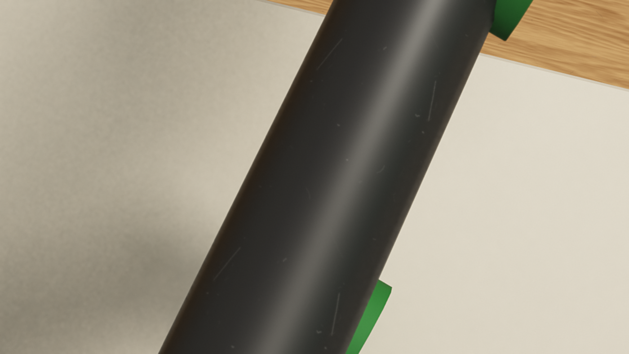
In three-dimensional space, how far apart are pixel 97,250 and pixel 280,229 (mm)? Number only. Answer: 445
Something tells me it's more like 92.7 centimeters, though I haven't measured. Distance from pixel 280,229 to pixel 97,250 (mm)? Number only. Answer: 445
